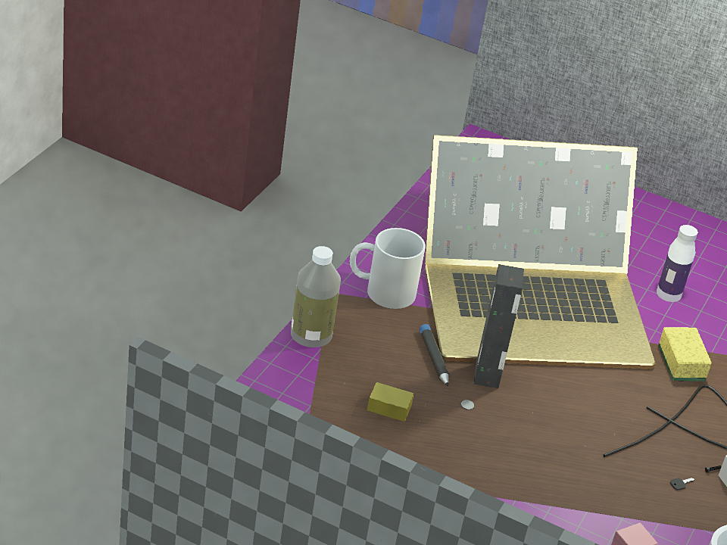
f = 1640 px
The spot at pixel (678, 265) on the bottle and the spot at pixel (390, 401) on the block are 0.59 meters apart.
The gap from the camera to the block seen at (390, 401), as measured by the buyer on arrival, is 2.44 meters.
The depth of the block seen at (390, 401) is 2.44 meters.
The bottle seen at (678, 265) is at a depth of 2.71 meters.
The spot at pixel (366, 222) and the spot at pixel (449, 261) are 1.15 meters apart.
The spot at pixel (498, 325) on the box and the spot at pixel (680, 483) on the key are 0.35 meters apart.
